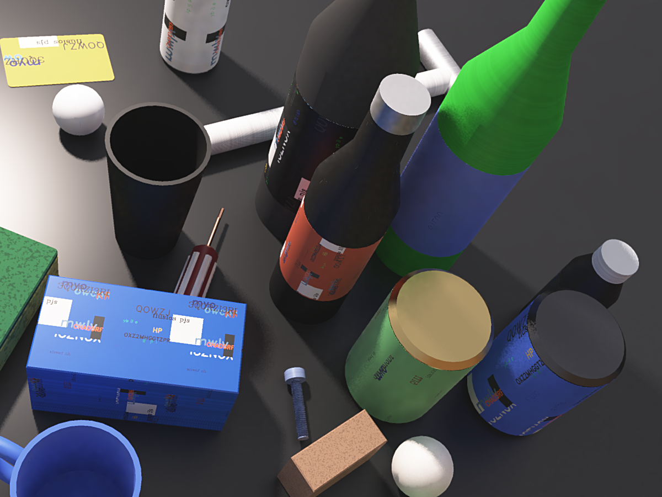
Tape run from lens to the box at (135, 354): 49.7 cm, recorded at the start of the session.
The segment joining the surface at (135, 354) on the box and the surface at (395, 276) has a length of 25.3 cm.
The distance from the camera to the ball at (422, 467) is 54.4 cm.
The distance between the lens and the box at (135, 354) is 49.7 cm.
